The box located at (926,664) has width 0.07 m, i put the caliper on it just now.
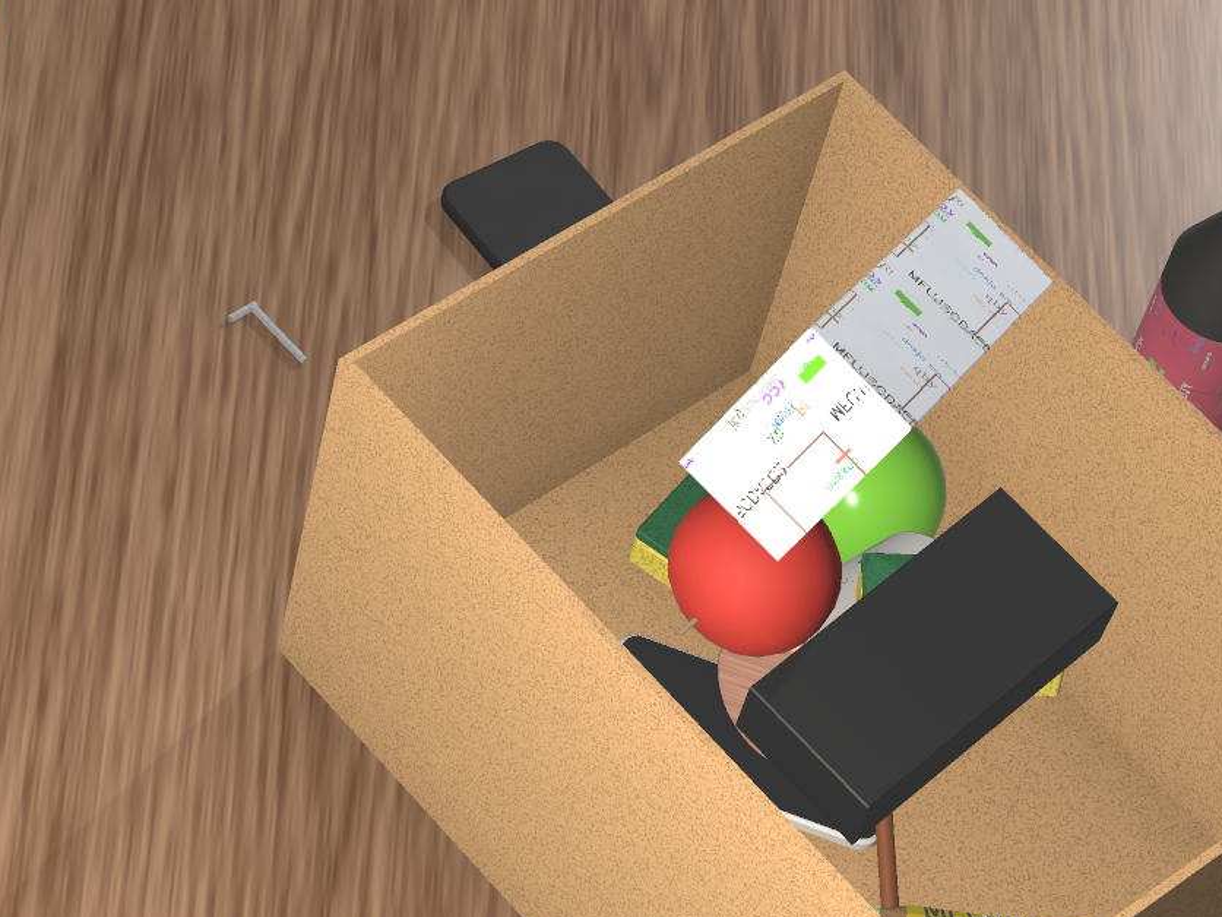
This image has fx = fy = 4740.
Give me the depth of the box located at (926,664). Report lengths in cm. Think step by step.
Physical span = 7.0 cm, as given
Edge pixels: (868, 593), (984, 734)
Span in the image = √((984 − 868)² + (734 − 593)²) = 183 px
Depth = focal length × physical span / span in the image = 4740 × 7.0 / 183 = 181.3 cm
